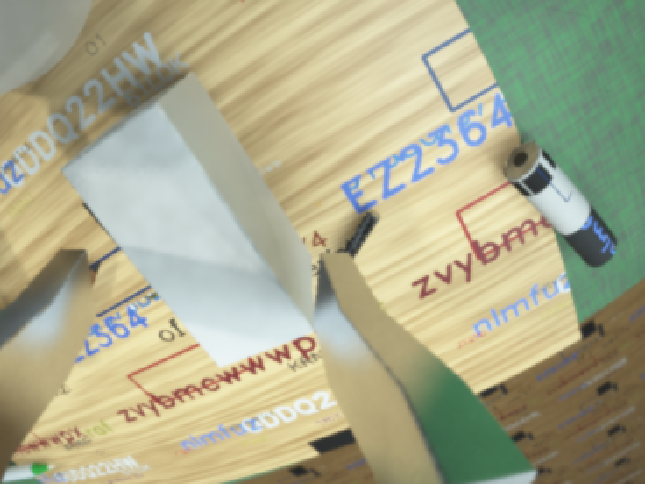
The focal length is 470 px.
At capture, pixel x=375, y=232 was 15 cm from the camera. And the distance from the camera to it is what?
15 cm
